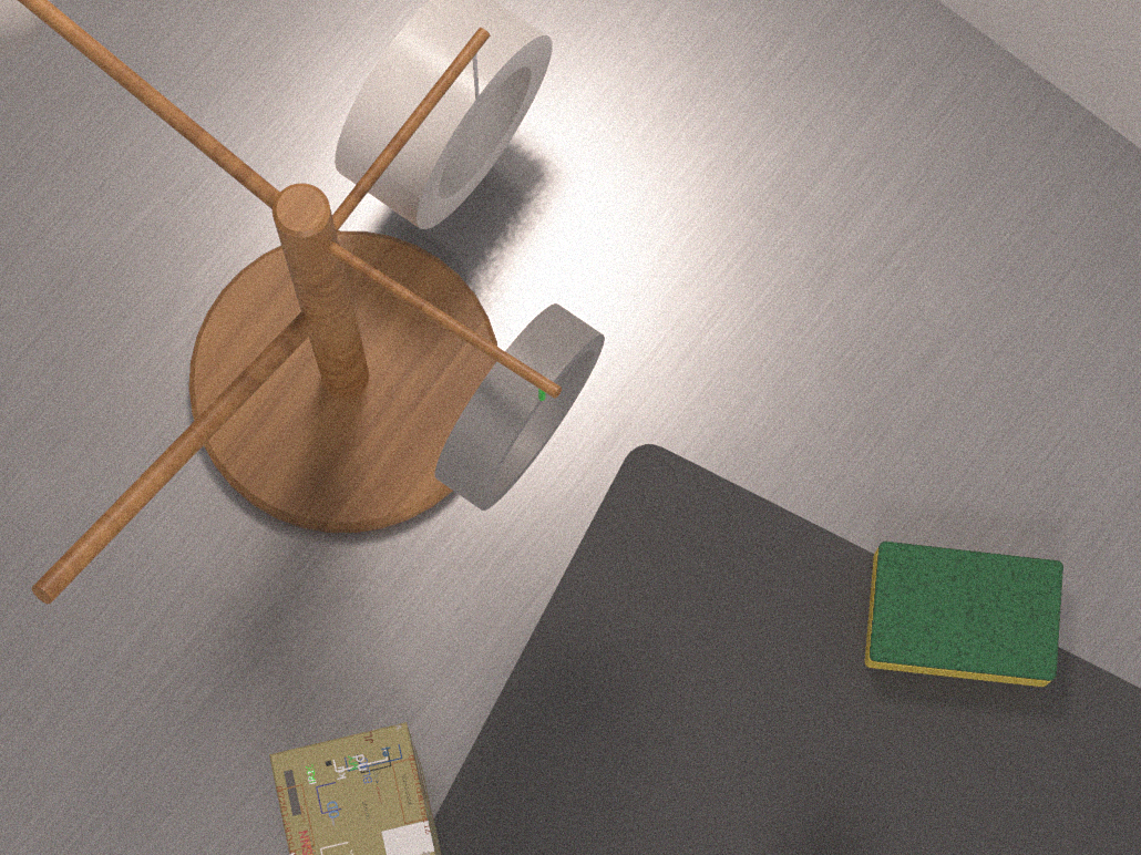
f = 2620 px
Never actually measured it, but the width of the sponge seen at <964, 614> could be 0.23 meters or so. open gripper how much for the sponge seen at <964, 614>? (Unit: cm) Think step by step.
Distance from the camera ≈ 128.6 cm
Opposite edges: (958, 677), (972, 550)
Size in the image = √((972 - 958)² + (677 - 550)²) = 128 px
Actual size = distance from the camera · size in the image / focal length = 128.6 · 128 / 2620 = 6.3 cm
